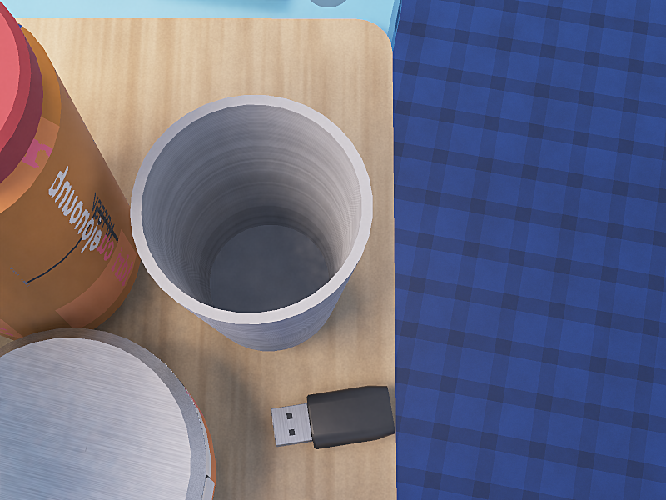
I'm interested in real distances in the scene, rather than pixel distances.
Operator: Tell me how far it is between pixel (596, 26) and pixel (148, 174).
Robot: 0.914 m
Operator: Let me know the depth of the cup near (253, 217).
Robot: 0.377 m
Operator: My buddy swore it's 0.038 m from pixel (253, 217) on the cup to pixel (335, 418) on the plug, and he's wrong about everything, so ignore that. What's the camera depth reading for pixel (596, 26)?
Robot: 1.139 m
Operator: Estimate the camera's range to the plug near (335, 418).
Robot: 0.358 m
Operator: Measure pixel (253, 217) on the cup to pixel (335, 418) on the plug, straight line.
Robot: 0.073 m
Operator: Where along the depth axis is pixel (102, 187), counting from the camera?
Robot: 0.318 m
